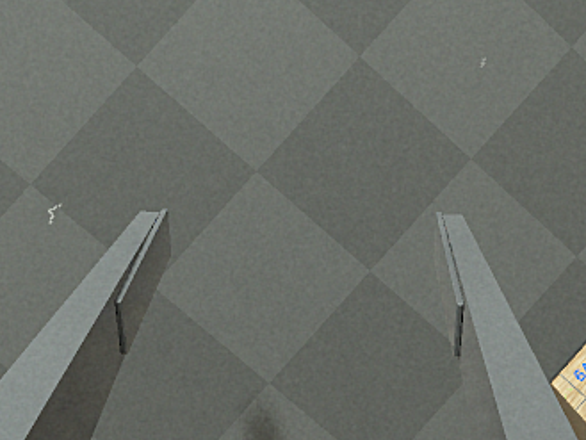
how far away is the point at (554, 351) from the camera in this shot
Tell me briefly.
Approximately 21.5 centimetres.

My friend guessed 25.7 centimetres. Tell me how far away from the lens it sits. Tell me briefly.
Its depth is about 21.5 centimetres.

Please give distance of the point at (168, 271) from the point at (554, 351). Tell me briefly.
10.8 centimetres

